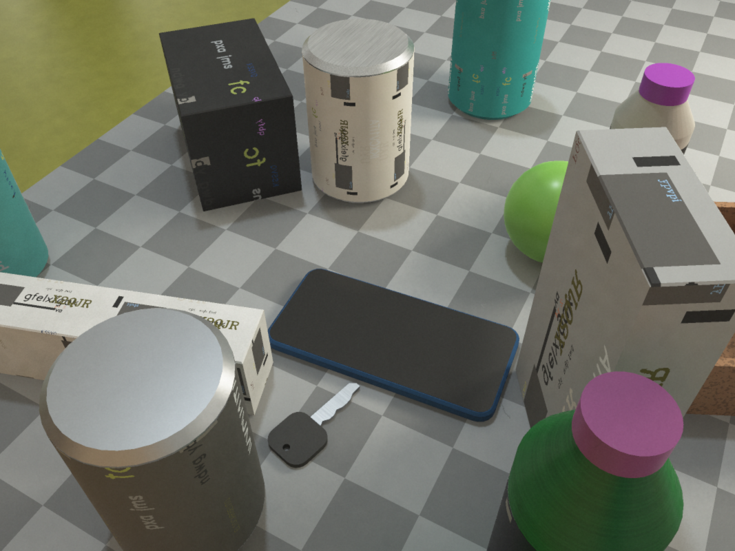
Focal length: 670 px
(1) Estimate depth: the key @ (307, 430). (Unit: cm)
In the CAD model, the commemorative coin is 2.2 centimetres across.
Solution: It's about 36.2 centimetres away.
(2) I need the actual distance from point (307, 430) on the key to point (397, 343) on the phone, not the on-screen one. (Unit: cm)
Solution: Looks like 7.5 centimetres.
